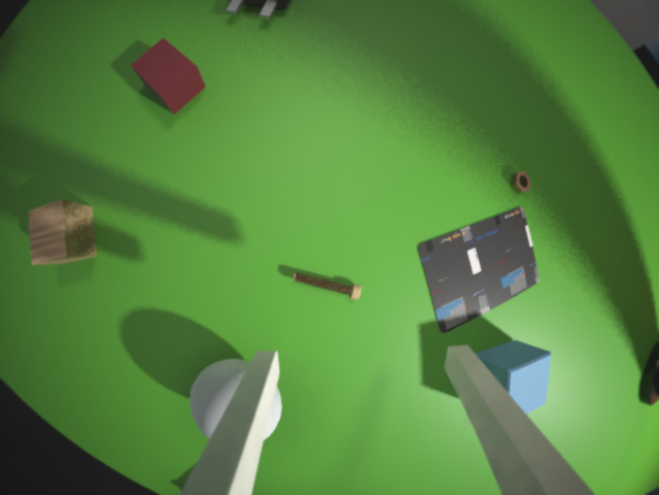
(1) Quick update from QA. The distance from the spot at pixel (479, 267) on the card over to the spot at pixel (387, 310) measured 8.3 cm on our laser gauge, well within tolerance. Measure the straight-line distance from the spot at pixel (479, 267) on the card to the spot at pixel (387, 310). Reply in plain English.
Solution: You said it's 8.3 cm.
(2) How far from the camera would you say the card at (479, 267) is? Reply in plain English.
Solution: It's 21.8 cm away.
